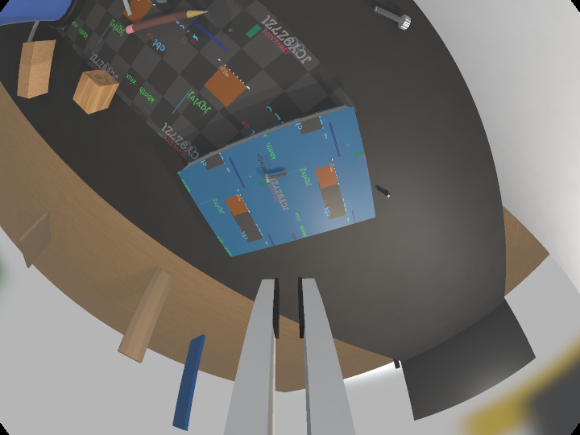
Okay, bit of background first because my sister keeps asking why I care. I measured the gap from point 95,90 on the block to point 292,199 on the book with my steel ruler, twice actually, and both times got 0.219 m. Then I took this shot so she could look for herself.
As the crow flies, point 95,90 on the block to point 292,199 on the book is 0.219 m.
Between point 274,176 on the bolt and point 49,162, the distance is 1.718 m.
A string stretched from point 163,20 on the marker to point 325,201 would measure 0.227 m.
